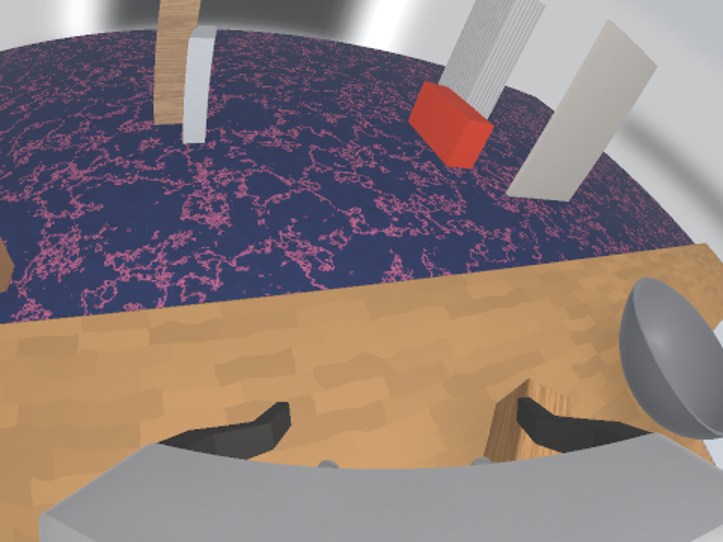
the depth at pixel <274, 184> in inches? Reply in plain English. 58.3 inches.
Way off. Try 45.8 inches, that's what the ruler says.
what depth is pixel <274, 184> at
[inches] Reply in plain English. The stated value is 45.8 inches.
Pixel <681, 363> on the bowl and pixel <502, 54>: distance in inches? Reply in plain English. 77.6 inches
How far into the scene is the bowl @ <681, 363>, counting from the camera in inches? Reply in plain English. The camera is 7.6 inches from the bowl @ <681, 363>.
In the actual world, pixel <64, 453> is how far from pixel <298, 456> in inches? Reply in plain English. I get 3.7 inches.
